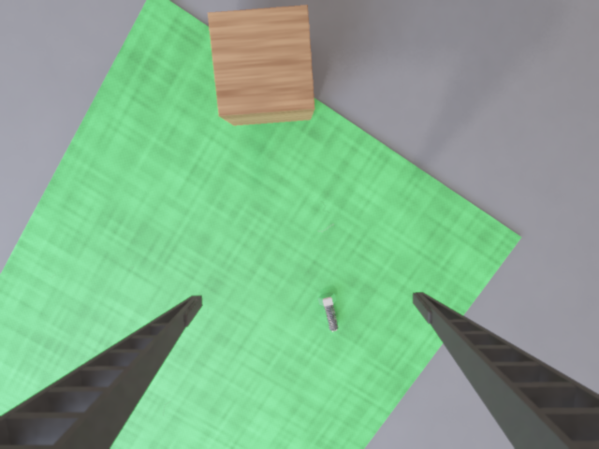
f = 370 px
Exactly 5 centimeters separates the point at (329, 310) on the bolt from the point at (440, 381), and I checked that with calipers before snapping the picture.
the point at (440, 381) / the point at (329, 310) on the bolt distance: 5 centimeters
